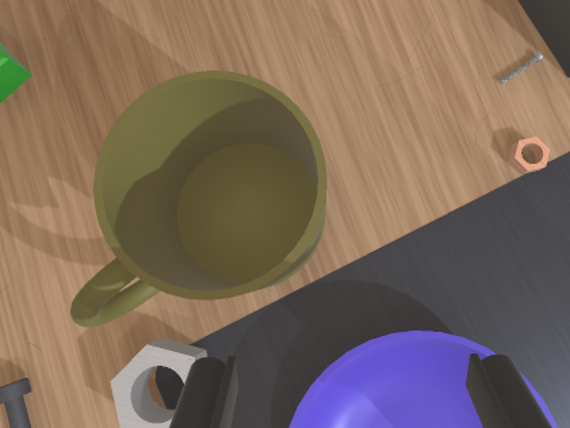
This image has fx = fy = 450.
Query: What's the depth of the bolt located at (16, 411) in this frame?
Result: 221mm
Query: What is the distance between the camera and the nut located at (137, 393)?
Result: 215mm
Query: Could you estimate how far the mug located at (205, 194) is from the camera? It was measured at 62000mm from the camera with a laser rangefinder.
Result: I think there's been a mix-up: it looks like 234mm, not 62000mm.
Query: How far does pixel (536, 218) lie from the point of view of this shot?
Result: 222mm
